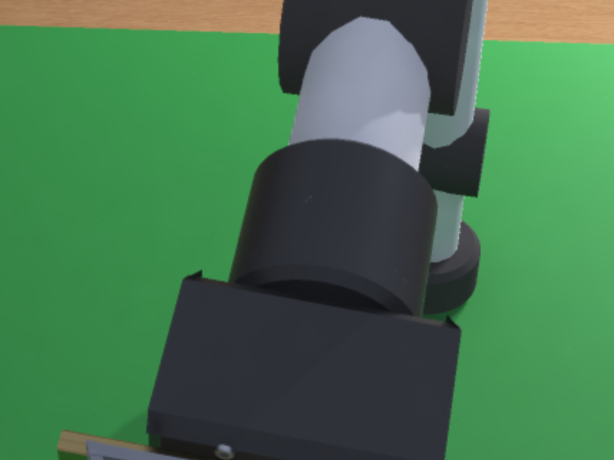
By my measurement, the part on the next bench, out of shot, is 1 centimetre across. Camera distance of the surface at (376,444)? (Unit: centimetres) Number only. 38.5
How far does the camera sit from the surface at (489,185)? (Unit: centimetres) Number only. 104.7
